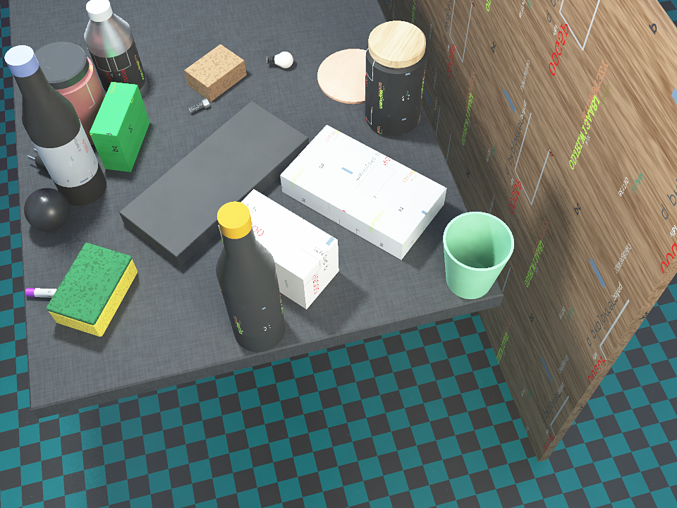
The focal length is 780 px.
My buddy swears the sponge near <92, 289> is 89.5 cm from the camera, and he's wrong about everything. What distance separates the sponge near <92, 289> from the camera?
89.4 cm
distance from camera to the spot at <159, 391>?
172.1 cm
